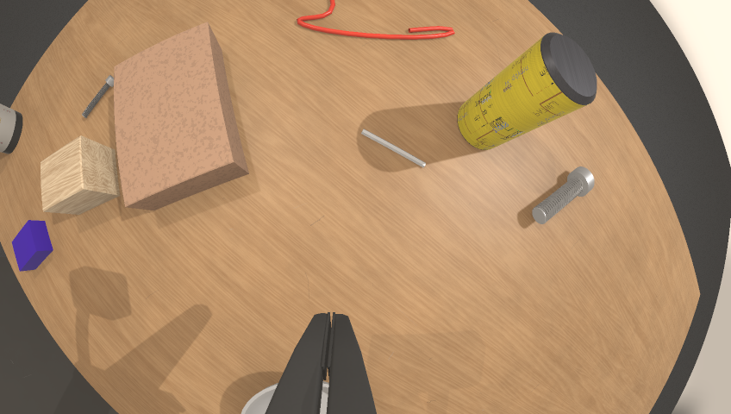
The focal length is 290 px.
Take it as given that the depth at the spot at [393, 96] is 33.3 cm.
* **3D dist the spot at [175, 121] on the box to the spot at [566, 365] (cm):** 62.8
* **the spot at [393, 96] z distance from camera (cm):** 33.3
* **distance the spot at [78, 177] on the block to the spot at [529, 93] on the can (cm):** 44.4
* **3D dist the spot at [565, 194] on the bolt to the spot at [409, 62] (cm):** 26.9
